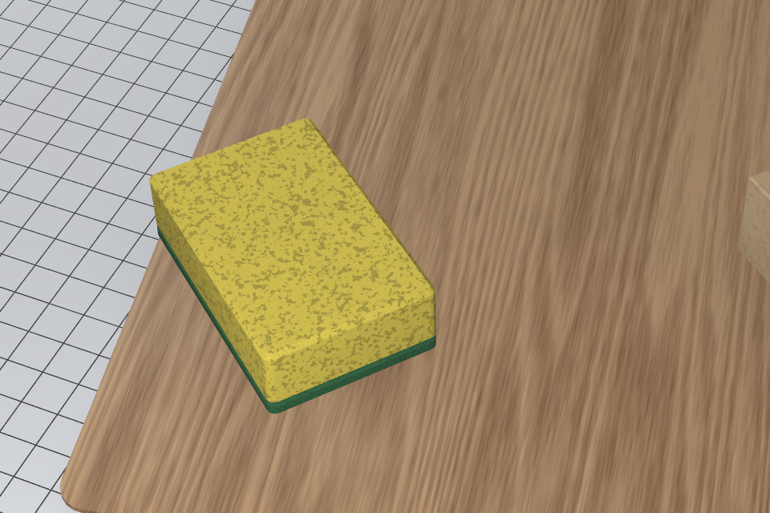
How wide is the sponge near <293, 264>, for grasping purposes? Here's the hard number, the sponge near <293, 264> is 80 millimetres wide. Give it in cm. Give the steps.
Actual size = 8.0 cm (your figure)
So the width is 8.0 cm.
